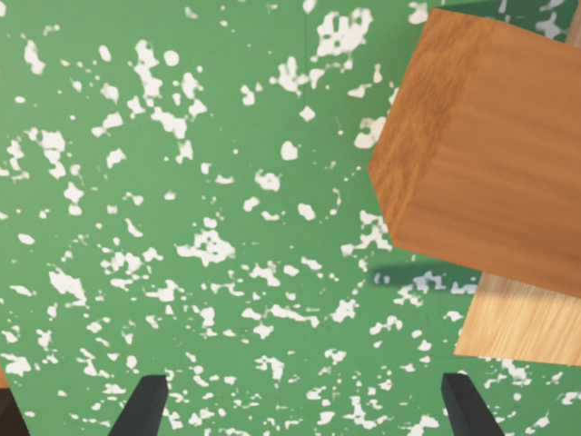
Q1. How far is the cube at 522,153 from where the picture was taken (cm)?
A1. Its depth is about 9 centimetres.

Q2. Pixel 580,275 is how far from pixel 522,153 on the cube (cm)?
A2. About 3.6 centimetres apart.

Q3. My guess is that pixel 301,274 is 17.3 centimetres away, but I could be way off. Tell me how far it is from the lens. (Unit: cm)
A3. 16.5 centimetres or so.

